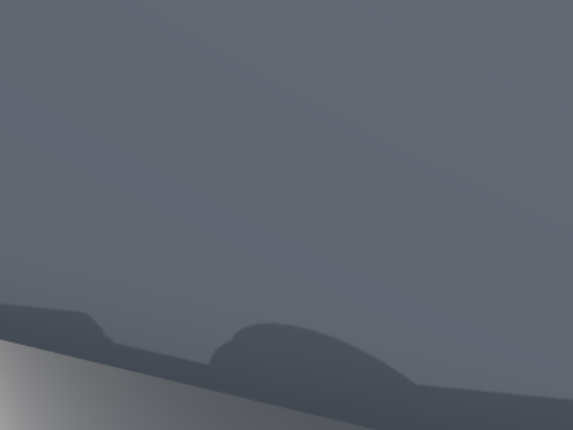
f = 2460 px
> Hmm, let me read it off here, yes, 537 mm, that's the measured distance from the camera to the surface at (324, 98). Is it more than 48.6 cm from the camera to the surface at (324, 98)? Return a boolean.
true
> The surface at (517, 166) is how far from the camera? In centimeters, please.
51.9 cm
